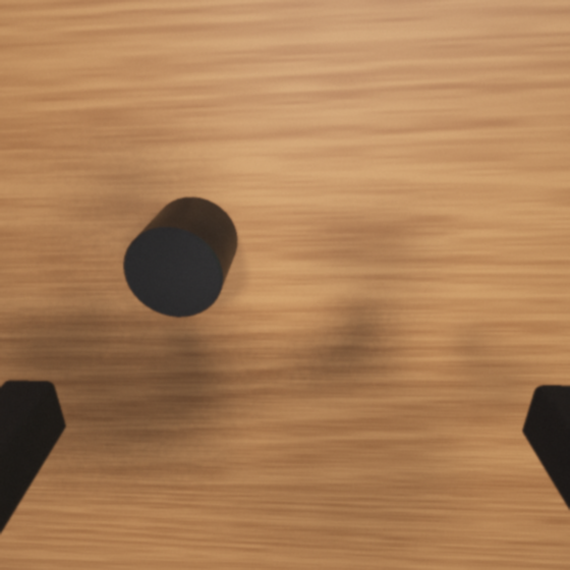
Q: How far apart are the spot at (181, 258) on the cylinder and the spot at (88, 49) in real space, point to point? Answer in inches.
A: 3
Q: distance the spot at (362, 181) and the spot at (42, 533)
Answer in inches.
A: 11.1
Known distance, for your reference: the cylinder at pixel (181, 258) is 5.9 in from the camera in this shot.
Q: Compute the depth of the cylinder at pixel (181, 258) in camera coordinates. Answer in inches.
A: 5.9
